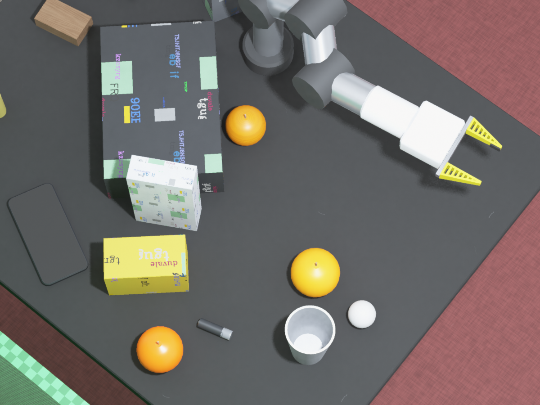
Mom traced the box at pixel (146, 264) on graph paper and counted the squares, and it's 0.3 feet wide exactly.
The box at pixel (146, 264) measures 0.3 feet across.
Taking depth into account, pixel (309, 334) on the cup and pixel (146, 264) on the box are 0.6 feet apart.
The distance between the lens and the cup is 5.2 feet.
